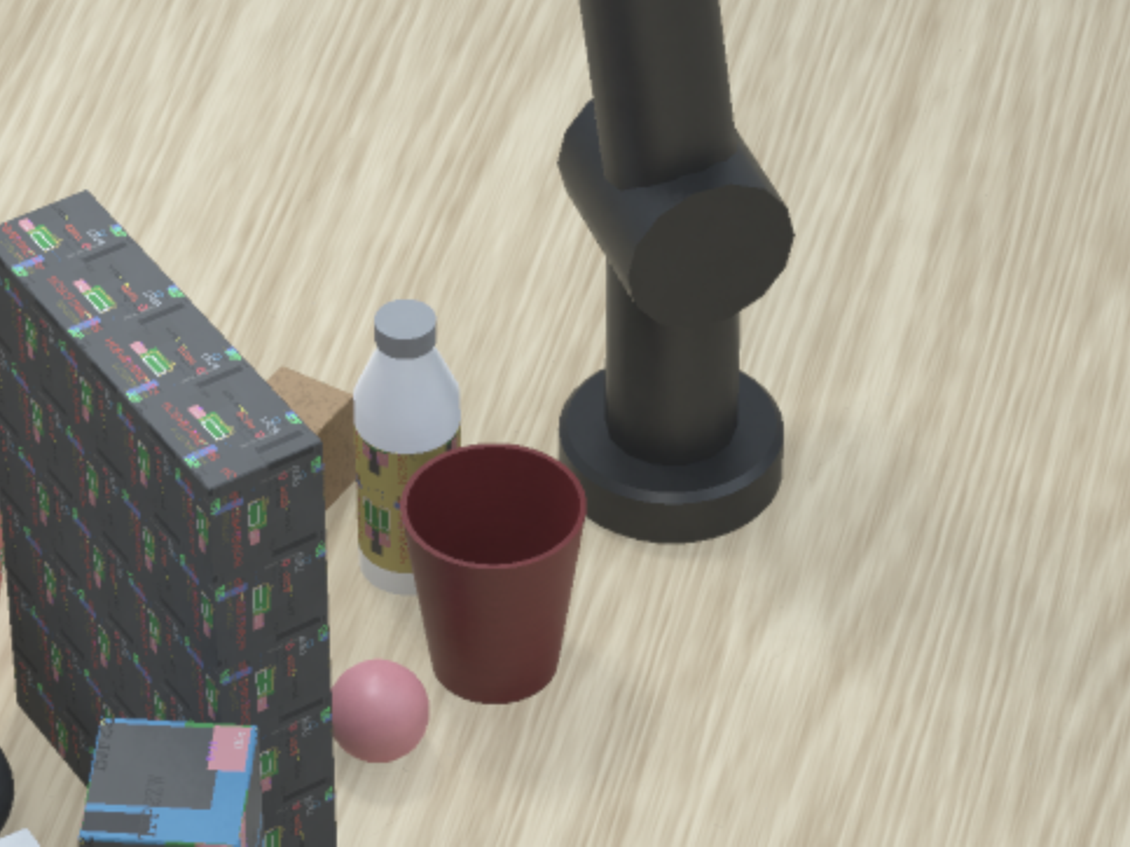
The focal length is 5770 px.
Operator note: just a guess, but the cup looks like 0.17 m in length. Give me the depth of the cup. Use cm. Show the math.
Physical size ≈ 12.3 cm
Edge pixels: (481, 445), (531, 693)
Apparent size = √((531 − 481)² + (693 − 445)²) = 253 px
Distance from the camera = focal length × physical size ÷ apparent size = 5770 × 12.3 ÷ 253 = 280.5 cm
